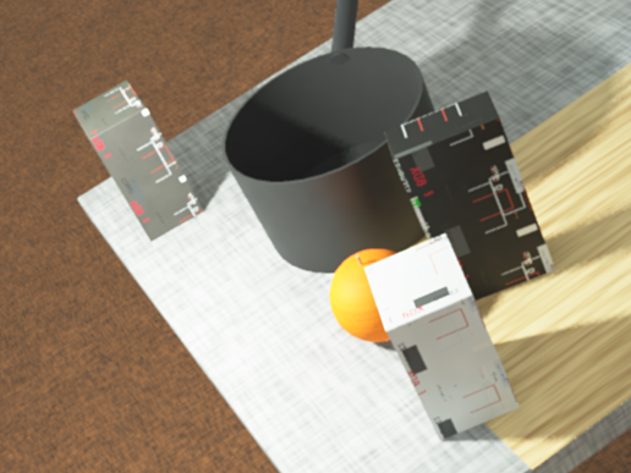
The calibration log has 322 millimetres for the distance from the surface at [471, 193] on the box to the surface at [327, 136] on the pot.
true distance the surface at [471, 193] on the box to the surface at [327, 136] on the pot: 322 millimetres
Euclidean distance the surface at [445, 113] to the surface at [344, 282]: 168 millimetres
